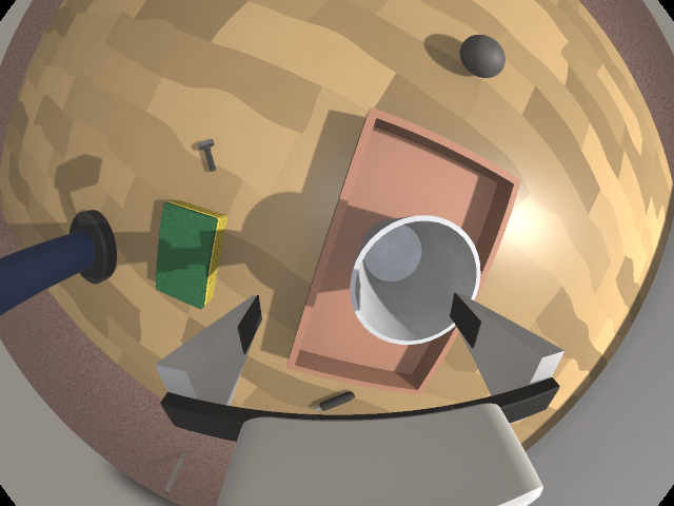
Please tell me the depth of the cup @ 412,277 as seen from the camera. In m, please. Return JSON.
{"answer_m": 0.21}
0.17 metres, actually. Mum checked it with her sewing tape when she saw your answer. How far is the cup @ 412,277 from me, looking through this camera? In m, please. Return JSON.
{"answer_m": 0.17}
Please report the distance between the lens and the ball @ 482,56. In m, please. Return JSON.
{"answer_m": 0.11}
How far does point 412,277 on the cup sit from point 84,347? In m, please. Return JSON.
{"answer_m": 1.61}
